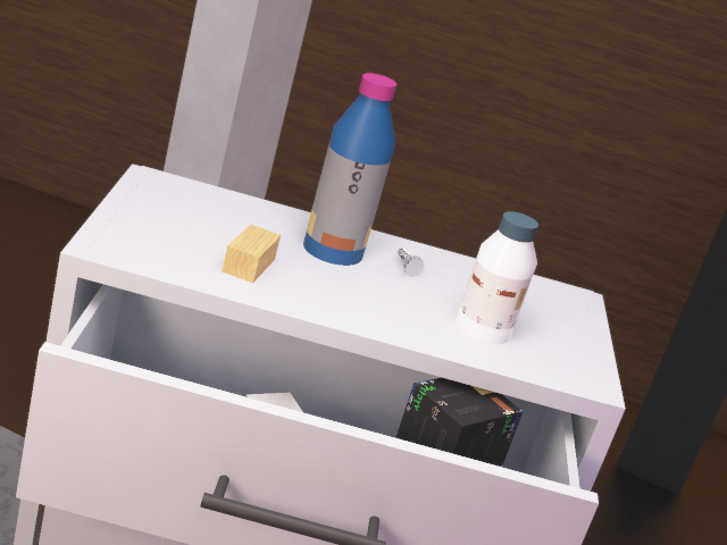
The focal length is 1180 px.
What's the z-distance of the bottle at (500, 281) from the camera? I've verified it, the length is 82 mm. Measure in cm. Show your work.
Actual span ≈ 8.2 cm (your figure)
Opposite edges: (479, 341), (522, 214)
Span in pixels = √((522 - 479)² + (341 - 214)²) = 134 px
Depth = focal length · actual span / span in pixels = 1180 · 8.2 / 134 = 72.2 cm
